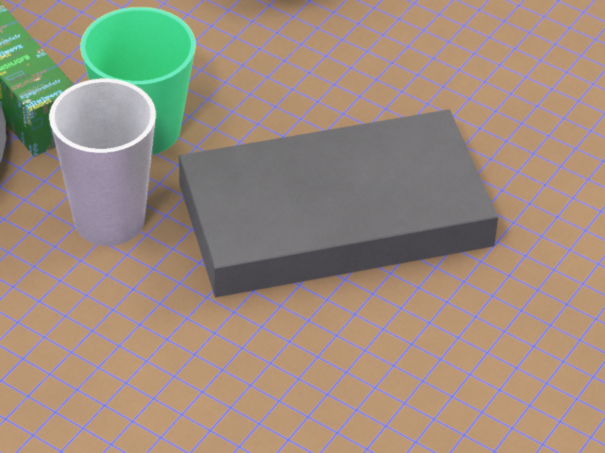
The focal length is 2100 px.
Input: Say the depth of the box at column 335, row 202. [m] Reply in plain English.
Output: 1.41 meters, roughly.
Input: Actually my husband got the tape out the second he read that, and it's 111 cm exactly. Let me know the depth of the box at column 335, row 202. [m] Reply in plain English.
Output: 1.11 meters.
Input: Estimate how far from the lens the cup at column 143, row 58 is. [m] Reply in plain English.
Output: 1.17 meters.
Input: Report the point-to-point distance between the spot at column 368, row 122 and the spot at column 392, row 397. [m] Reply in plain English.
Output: I get 0.2 meters.
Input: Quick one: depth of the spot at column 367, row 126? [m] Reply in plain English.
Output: 1.15 meters from the camera.
